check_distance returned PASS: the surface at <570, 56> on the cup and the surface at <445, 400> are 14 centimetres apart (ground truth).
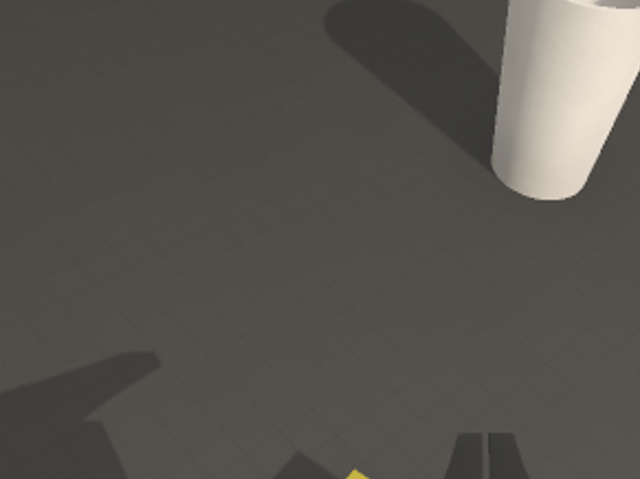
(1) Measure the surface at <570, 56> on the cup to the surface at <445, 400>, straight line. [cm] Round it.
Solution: 14 centimetres
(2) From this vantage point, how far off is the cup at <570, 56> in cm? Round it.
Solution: 31 centimetres
